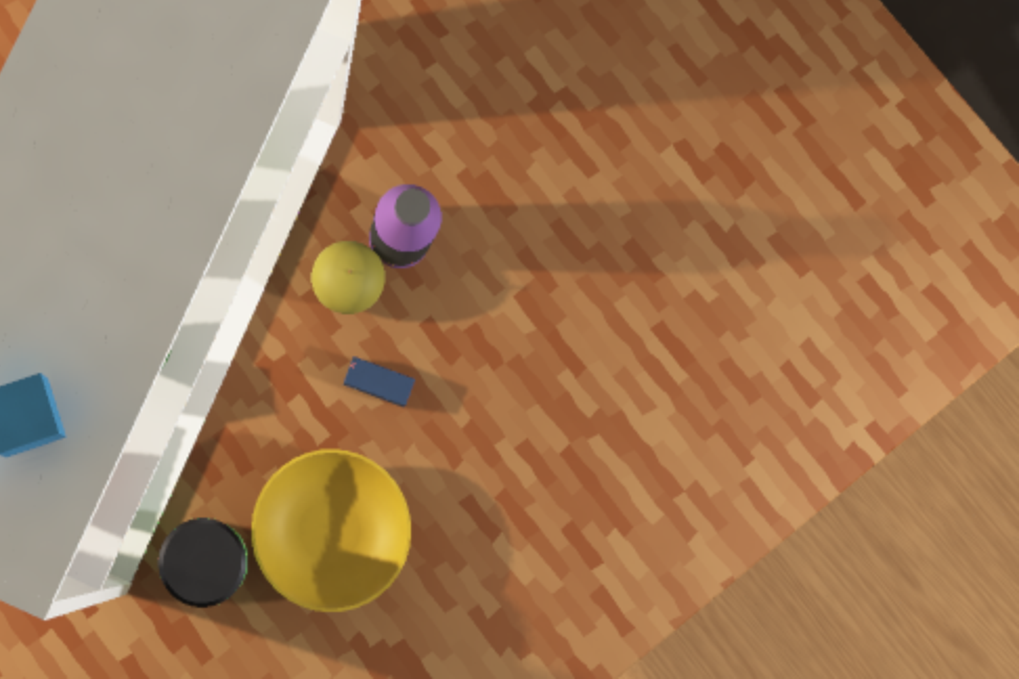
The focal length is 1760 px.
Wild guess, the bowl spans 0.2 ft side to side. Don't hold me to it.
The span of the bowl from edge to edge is 0.5 ft.
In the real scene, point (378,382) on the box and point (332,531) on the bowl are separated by 0.5 ft, point to point.
